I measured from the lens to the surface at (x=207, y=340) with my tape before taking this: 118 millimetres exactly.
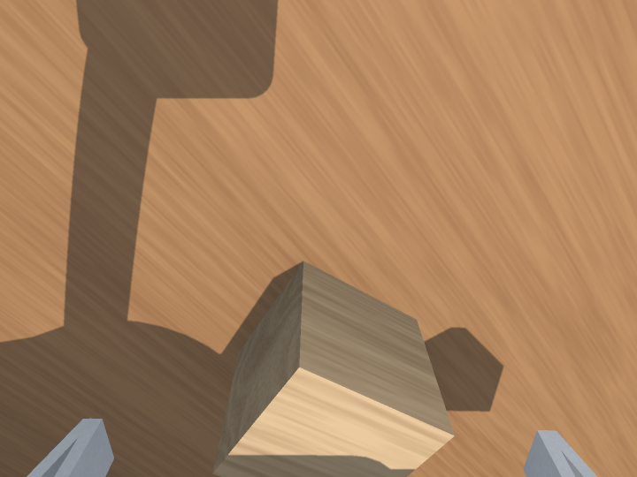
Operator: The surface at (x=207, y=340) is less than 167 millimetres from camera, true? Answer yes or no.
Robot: yes
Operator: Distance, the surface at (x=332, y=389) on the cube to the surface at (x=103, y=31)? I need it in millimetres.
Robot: 79 millimetres
